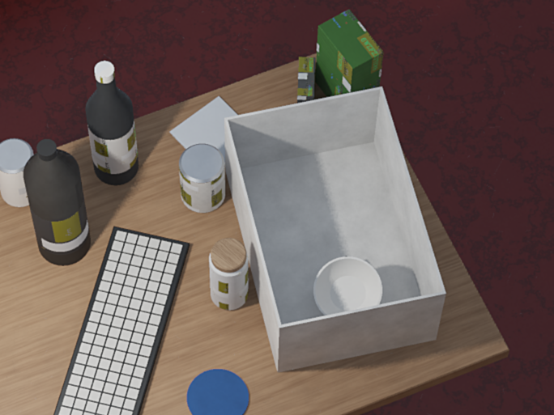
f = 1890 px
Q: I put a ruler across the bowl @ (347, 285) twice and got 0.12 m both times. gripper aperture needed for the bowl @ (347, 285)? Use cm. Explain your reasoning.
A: Real span ≈ 12.0 cm (as stated)
There's nothing to calculate: the width is 12.0 cm.
